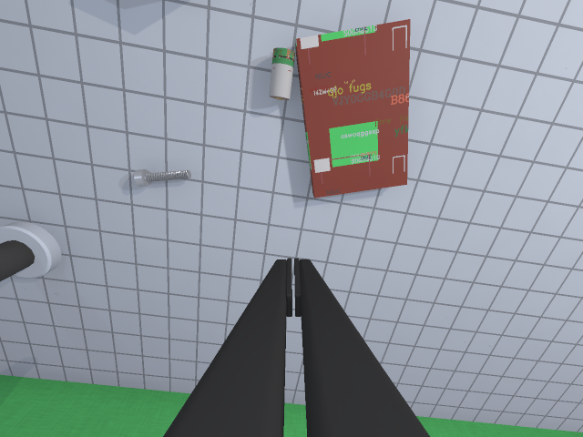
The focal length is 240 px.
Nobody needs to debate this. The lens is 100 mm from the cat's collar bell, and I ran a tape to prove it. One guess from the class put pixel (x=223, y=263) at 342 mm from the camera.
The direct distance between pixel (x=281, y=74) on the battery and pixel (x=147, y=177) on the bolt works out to 222 mm.
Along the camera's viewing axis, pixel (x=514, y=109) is 318 mm out.
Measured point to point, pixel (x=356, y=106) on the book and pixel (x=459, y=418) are 697 mm apart.
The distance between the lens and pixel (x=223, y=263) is 394 mm.
